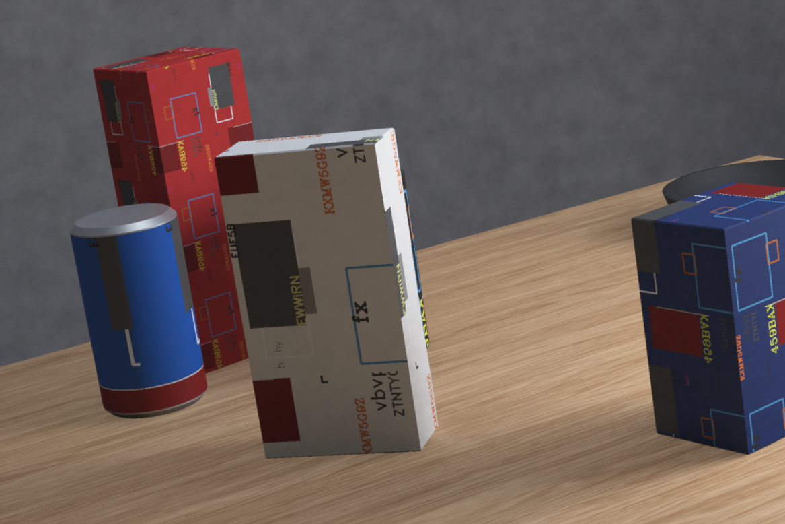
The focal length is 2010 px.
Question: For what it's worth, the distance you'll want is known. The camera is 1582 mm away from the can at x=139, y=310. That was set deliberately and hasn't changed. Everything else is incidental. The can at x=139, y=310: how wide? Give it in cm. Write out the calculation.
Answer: Distance from the camera: about 158.2 cm (as stated)
Opposite edges: (87, 321), (192, 301)
Apparent size = sqrt((192 - 87)^2 + (321 - 301)^2) = 107 px
Physical size = distance from the camera * apparent size / focal length = 158.2 * 107 / 2010 = 8.4 cm
